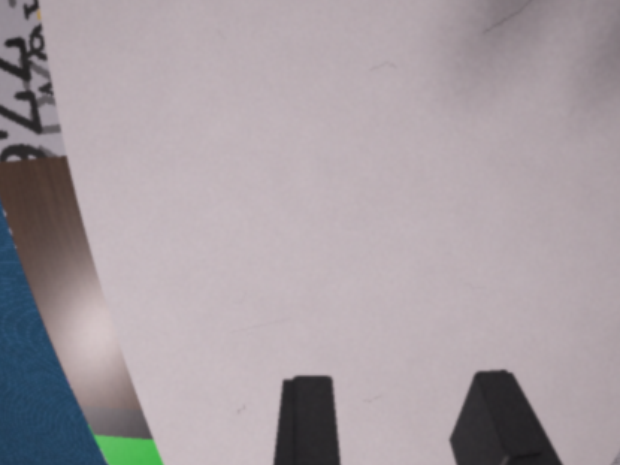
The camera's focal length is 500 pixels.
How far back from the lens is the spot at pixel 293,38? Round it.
12 centimetres.
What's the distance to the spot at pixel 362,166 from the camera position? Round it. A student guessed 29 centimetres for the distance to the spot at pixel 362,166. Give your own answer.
14 centimetres.
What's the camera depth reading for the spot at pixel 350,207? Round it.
15 centimetres.
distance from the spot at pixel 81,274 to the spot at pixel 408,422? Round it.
14 centimetres.
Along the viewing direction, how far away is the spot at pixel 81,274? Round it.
16 centimetres.
